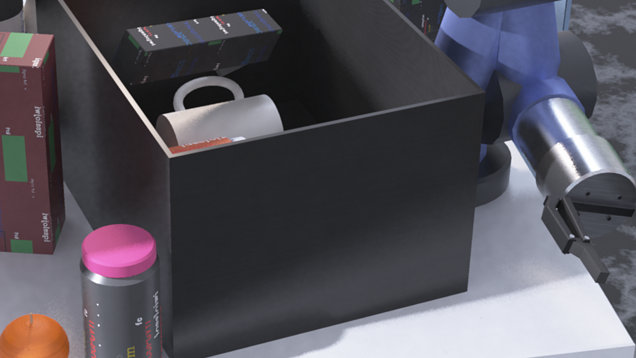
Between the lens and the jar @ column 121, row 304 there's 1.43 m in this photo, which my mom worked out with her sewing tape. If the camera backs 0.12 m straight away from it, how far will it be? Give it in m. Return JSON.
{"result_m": 1.55}

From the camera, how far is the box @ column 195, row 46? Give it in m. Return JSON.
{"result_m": 1.67}

